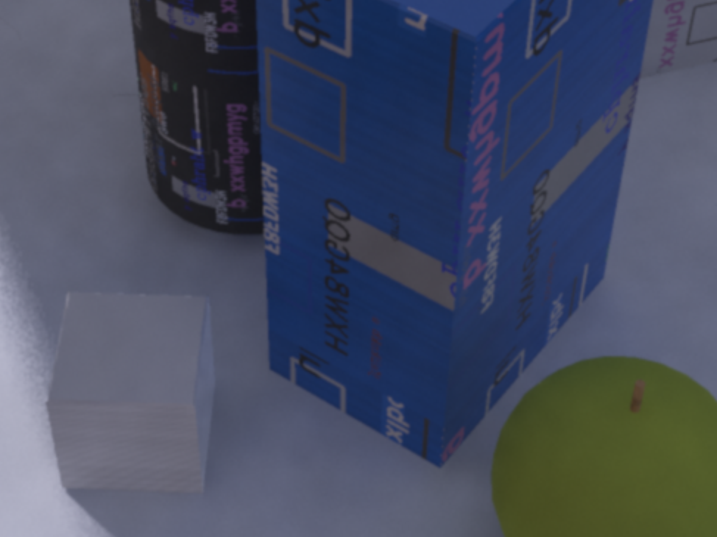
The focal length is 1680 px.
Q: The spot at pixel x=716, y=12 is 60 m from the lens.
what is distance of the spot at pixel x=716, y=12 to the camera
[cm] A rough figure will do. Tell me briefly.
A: About 60cm, going by the photo. Is 60 m a typo?
